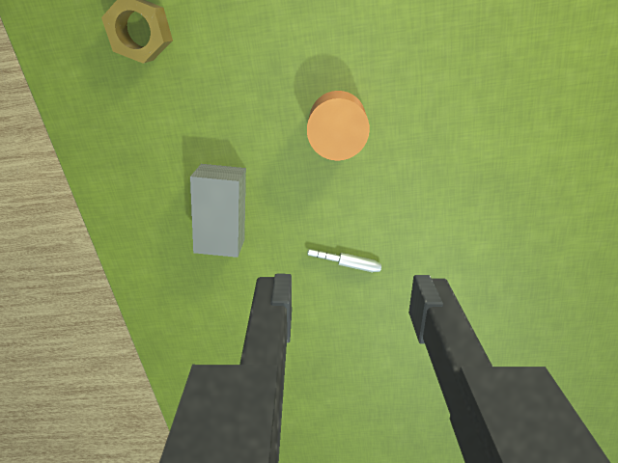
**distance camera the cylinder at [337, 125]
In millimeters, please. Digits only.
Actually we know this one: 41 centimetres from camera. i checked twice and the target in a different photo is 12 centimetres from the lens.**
410

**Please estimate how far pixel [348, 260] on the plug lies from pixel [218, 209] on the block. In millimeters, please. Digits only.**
162

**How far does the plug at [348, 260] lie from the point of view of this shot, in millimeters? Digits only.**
511

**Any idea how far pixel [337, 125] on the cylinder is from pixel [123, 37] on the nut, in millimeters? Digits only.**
218

